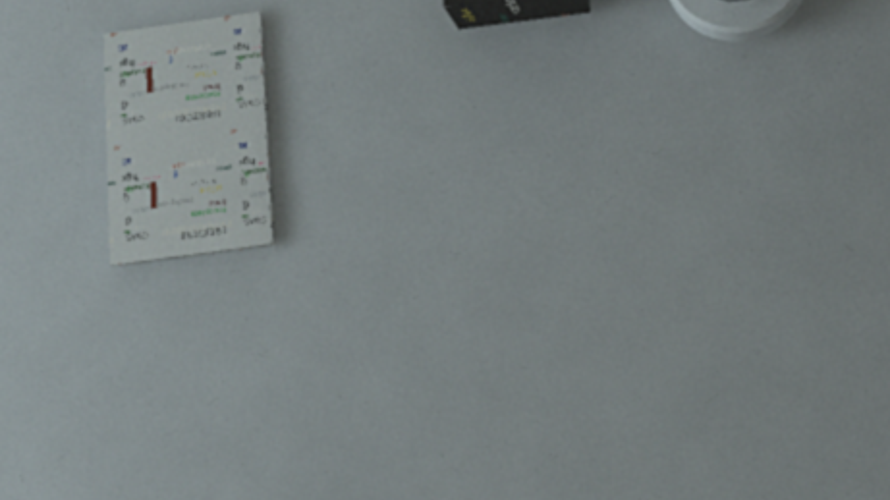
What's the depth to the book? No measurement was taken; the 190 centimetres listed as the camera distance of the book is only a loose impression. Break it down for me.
True span ~ 22.5 cm
Endpoints: (180, 24), (193, 255)
Span in pixels = sqrt((193 - 180)**2 + (255 - 24)**2) = 231 px
Focal length ~ 1880 px
Distance = focal length * true span / span in pixels = 1880 * 22.5 / 231 = 183.1 cm
